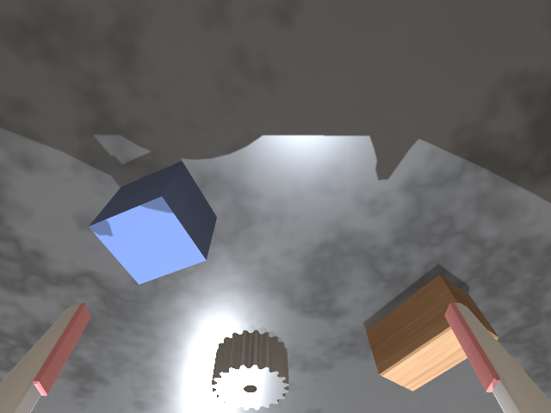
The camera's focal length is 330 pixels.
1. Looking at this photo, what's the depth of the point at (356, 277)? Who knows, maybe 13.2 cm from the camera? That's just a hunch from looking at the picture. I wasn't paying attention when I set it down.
~15.4 cm
